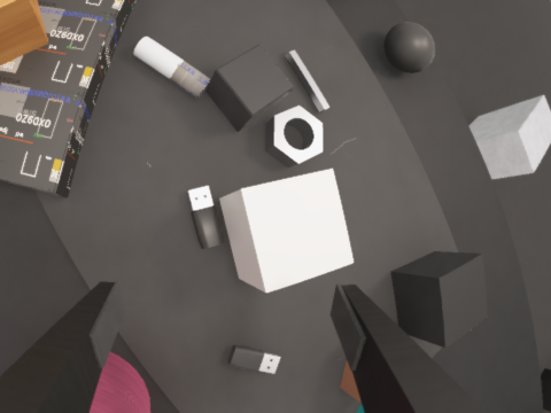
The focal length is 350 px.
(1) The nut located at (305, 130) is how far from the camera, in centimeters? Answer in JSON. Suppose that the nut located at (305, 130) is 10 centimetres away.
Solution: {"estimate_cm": 10}
